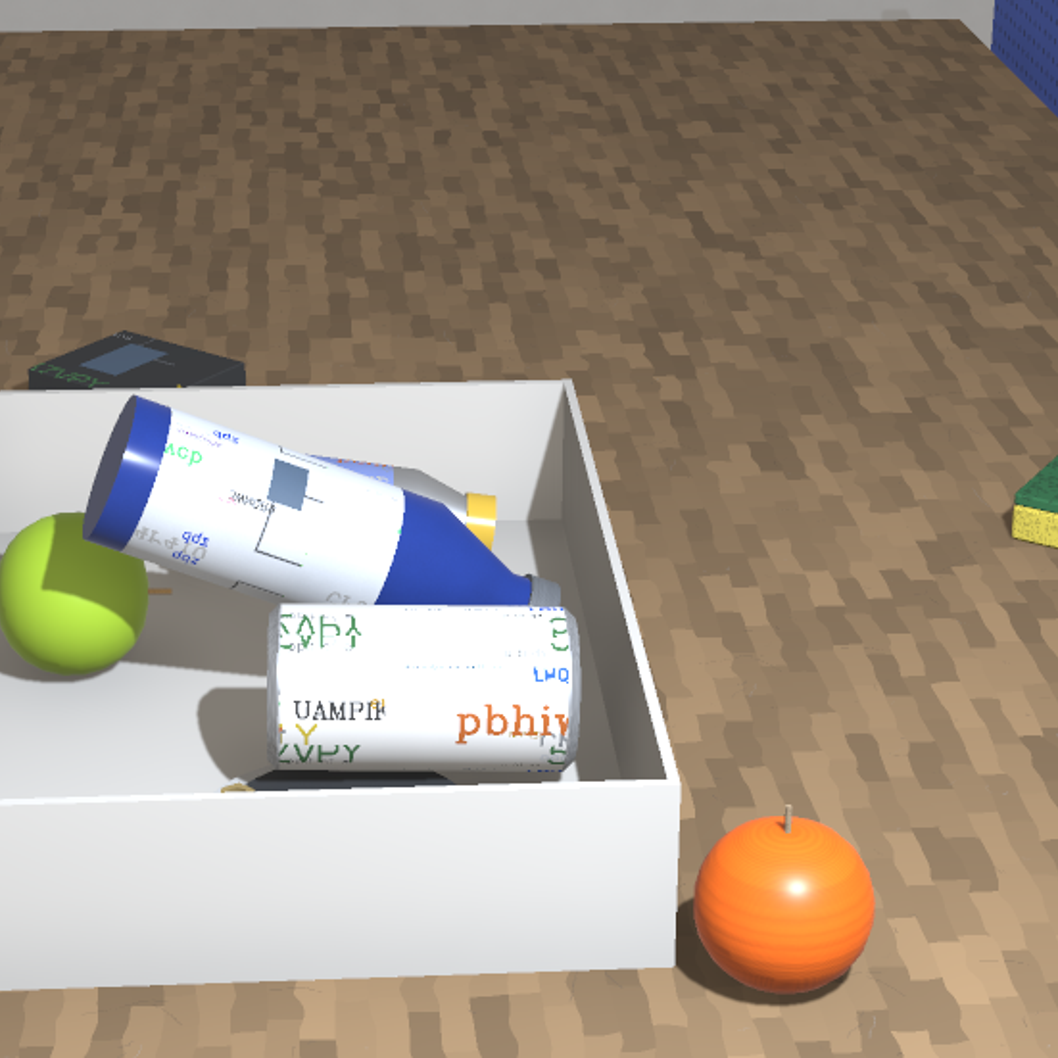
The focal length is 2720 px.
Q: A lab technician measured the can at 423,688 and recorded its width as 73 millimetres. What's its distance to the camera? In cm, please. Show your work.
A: Physical span: about 7.3 cm (given)
Edge pixels: (422, 771), (424, 606)
Span in the image = sqrt((424 - 422)^2 + (771 - 606)^2) = 165 px
Depth = focal length * physical span / span in the image = 2720 * 7.3 / 165 = 120.3 cm
